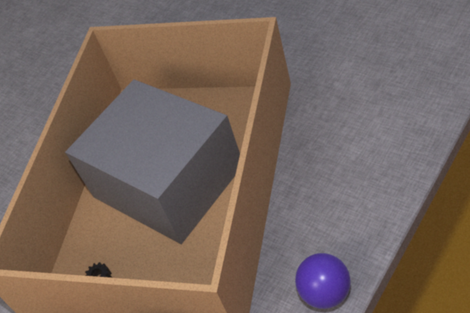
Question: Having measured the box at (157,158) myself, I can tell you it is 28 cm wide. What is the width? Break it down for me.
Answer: True size = 28.0 cm (given)
Answer: 28.0 cm
